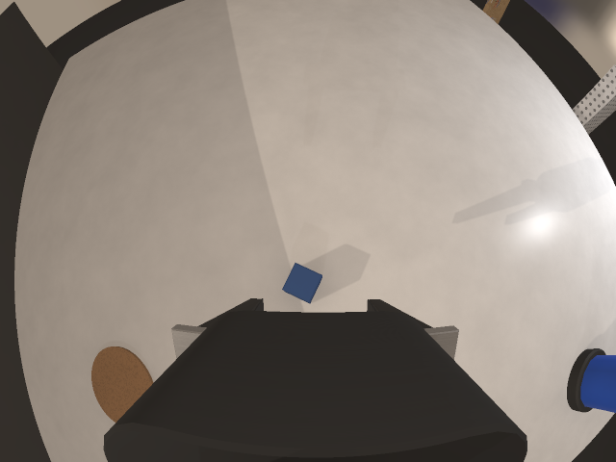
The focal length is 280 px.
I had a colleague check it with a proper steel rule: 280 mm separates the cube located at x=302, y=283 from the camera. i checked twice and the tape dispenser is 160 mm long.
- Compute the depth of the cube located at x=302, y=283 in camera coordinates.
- Based on your figure, 280 mm.
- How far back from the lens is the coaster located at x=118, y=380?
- The camera is 269 mm from the coaster located at x=118, y=380.
